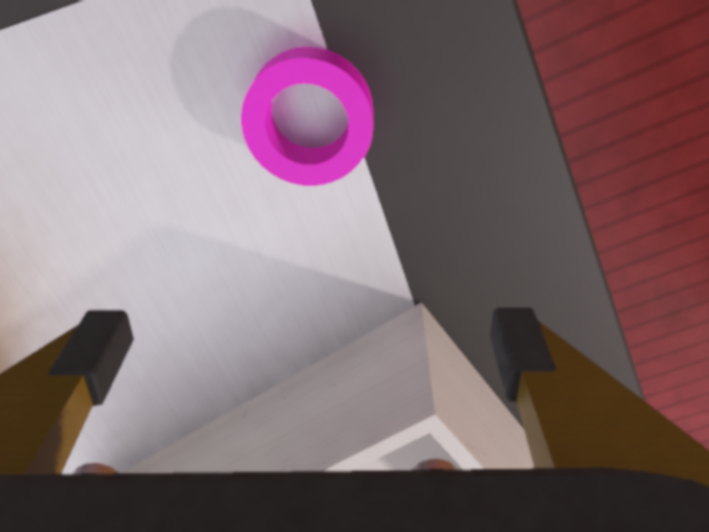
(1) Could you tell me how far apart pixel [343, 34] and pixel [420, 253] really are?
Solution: roughly 103 millimetres
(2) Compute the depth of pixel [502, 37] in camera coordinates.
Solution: roughly 241 millimetres
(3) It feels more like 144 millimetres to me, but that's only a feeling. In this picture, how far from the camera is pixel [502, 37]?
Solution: roughly 241 millimetres
